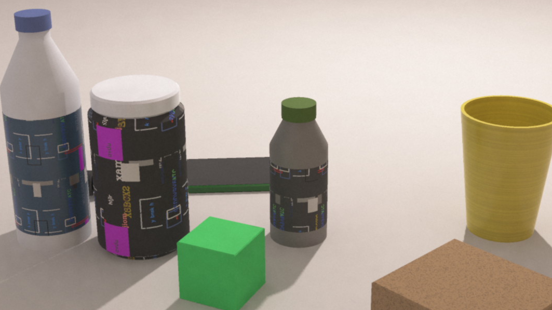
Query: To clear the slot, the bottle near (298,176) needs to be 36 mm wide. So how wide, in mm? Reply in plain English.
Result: For the bottle near (298,176), the width is 50 millimetres.
